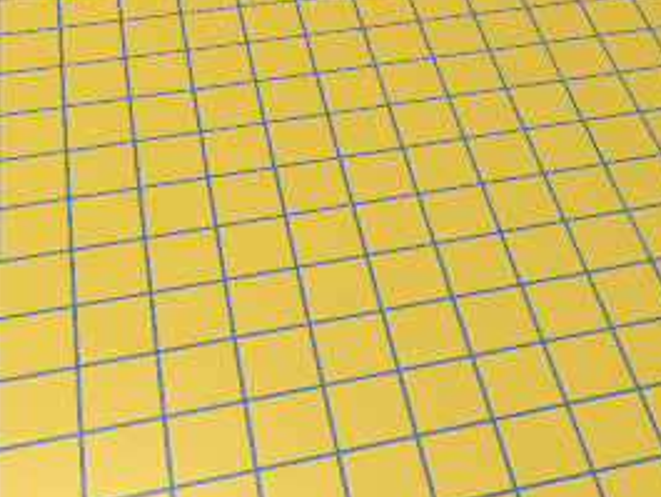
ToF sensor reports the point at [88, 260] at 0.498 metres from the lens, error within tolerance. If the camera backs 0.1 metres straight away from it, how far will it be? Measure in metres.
0.598 metres

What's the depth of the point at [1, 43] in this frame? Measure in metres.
0.589 metres

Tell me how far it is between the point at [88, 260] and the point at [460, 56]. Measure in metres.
0.209 metres

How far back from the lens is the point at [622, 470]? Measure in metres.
0.426 metres

